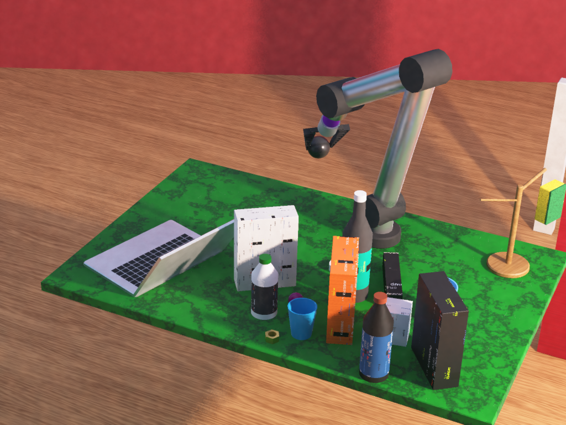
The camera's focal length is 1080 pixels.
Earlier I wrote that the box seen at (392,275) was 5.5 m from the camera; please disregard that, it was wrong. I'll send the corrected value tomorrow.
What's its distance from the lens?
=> The distance between the lens and the box seen at (392,275) is 2.81 m.
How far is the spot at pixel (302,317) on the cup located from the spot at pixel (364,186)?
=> The segment joining the spot at pixel (302,317) on the cup and the spot at pixel (364,186) has a length of 2.38 m.
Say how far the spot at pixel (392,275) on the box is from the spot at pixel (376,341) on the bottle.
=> Straight-line distance, the spot at pixel (392,275) on the box to the spot at pixel (376,341) on the bottle: 0.39 m.
